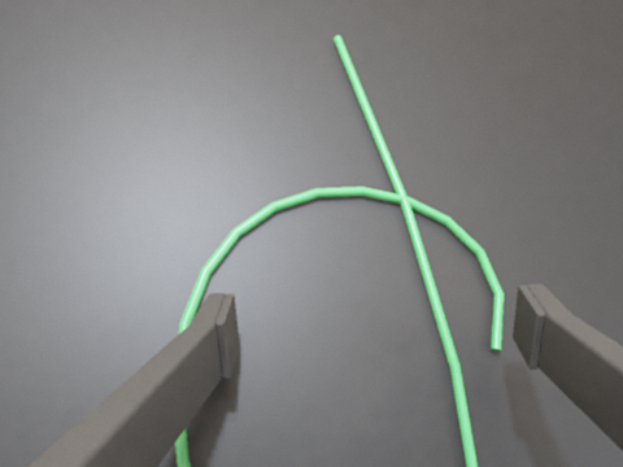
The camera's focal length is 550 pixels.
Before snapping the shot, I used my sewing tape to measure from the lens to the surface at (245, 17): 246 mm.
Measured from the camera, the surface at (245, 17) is 246 mm away.
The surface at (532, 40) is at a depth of 267 mm.
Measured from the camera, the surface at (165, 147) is 212 mm away.
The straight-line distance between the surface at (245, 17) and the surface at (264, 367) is 154 mm.
